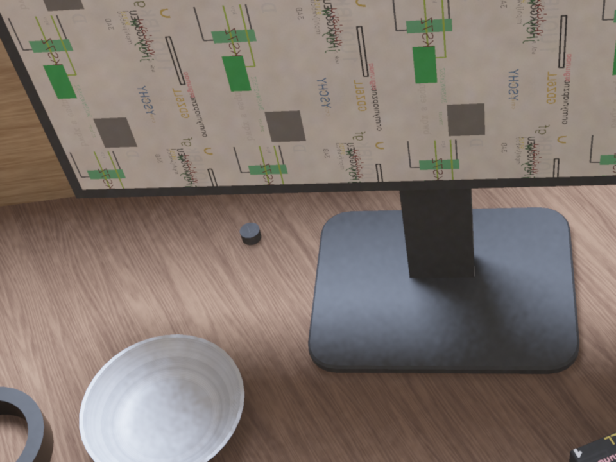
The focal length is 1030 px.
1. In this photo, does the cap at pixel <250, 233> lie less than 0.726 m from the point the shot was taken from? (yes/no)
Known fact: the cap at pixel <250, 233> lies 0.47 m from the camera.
Yes.
